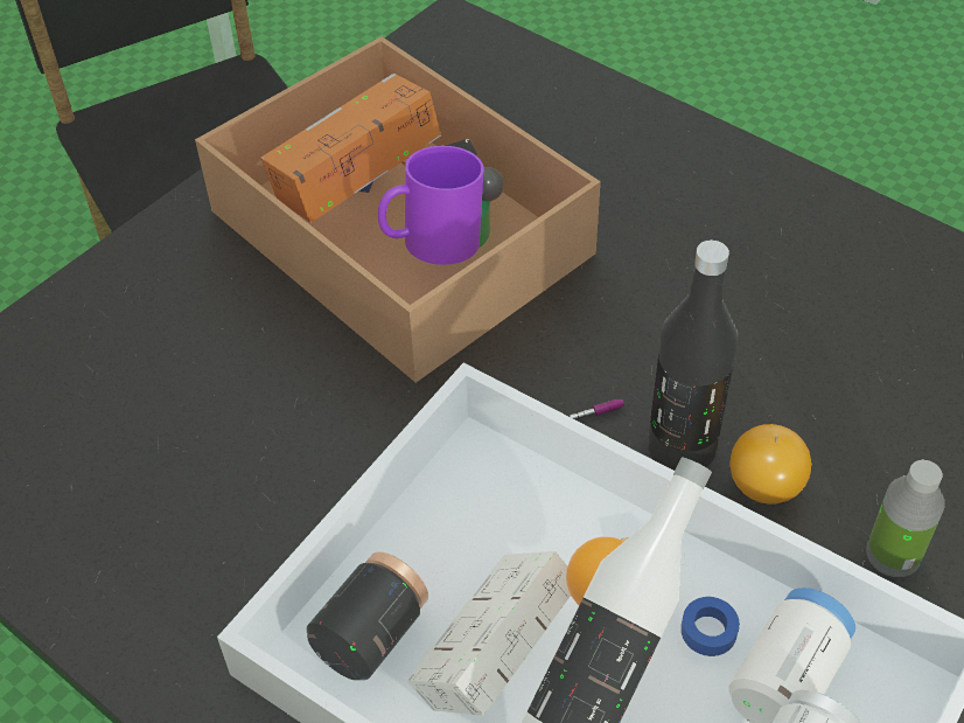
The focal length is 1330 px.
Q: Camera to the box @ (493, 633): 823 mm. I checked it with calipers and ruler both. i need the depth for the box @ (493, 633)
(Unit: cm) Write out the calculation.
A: Depth ≈ 82.3 cm (your figure)
No estimate is needed, so the answer is 82.3 cm.
